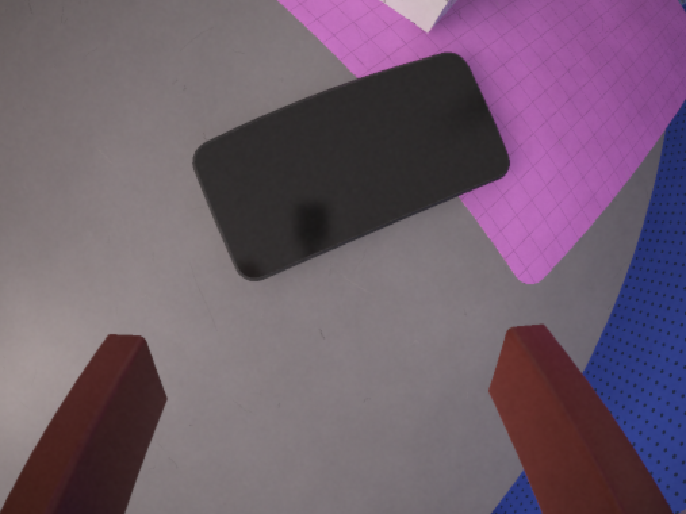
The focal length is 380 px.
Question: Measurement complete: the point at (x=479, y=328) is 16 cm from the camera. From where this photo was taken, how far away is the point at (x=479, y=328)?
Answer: 16 cm

